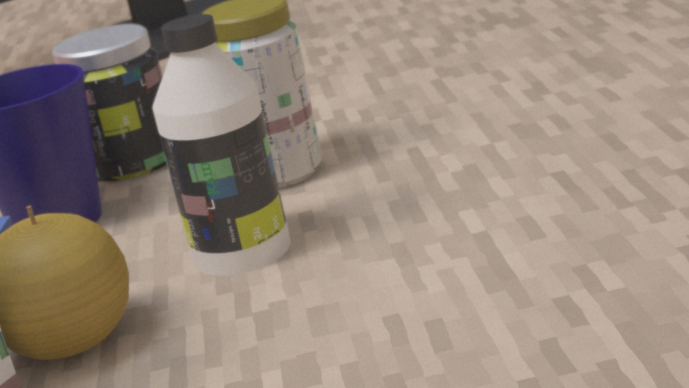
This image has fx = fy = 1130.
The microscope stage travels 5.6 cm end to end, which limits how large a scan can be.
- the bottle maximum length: 15.4 cm.
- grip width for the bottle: 6.1 cm.
